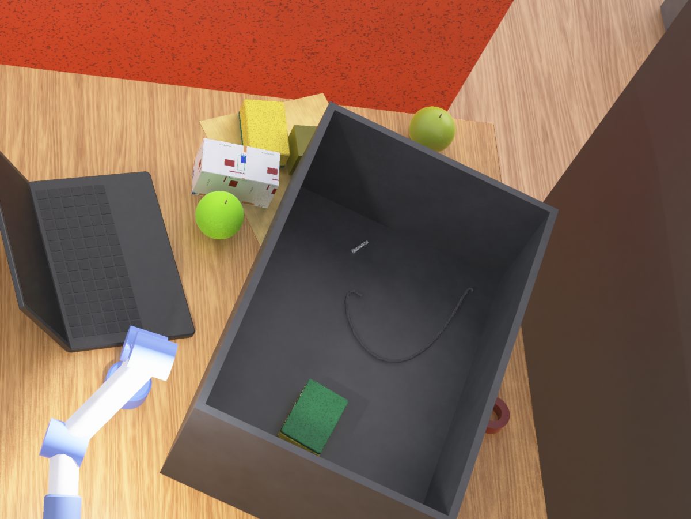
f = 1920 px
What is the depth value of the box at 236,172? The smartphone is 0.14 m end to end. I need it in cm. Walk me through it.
Actual size ≈ 13.8 cm
Edge pixels: (193, 165), (278, 181)
Size in pixels = √((278 - 193)² + (181 - 165)²) = 86 px
Distance from the camera = focal length · actual size / size in pixels = 1920 · 13.8 / 86 = 308.1 cm
